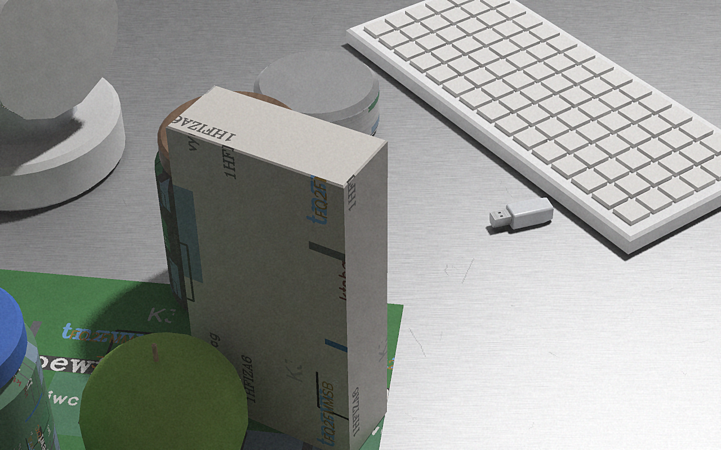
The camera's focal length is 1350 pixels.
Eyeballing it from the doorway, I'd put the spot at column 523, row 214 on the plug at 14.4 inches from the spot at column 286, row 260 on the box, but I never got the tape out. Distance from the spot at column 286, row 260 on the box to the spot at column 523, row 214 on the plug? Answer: 9.8 inches
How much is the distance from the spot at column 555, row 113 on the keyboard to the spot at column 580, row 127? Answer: 0.9 inches
